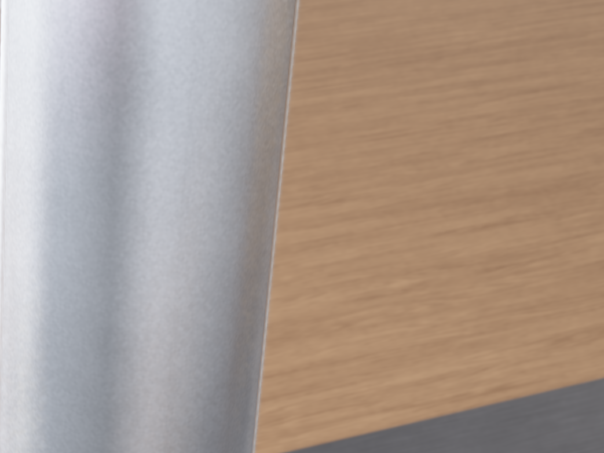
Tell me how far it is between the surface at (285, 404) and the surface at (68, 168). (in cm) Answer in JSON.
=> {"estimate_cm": 174}
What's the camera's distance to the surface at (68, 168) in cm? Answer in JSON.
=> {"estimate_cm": 18}
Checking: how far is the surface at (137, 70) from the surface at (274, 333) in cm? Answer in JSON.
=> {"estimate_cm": 192}
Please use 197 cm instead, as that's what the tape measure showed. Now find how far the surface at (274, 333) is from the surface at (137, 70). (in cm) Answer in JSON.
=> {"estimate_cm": 197}
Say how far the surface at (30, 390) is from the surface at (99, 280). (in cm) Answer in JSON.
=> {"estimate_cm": 3}
